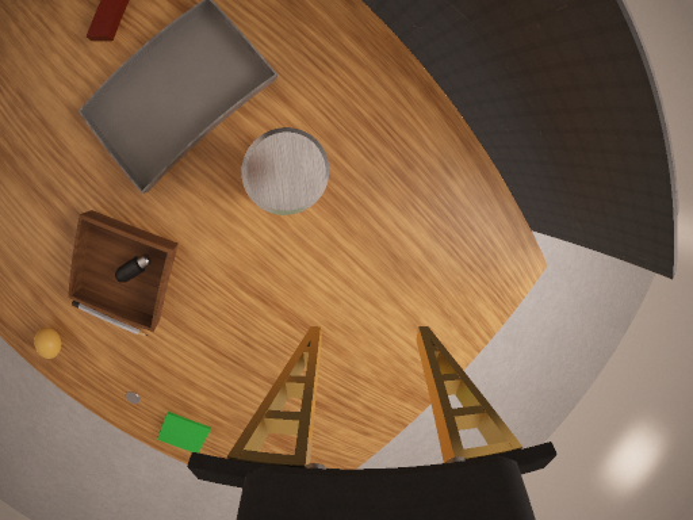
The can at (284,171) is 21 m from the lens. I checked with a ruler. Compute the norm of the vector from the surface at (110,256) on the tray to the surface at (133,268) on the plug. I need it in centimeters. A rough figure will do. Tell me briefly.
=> Just about 4 centimeters.
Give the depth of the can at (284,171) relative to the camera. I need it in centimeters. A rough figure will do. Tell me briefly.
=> It looks closer to 21 centimeters, so I'd double-check that 21 m.
